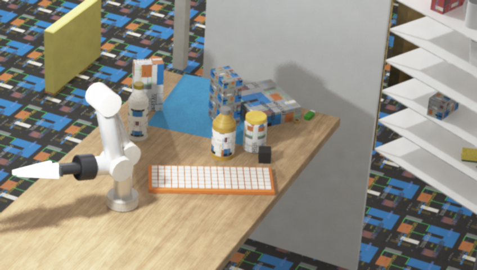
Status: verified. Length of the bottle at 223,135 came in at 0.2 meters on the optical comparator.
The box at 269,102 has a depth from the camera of 5.18 meters.
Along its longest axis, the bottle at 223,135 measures 0.2 meters.
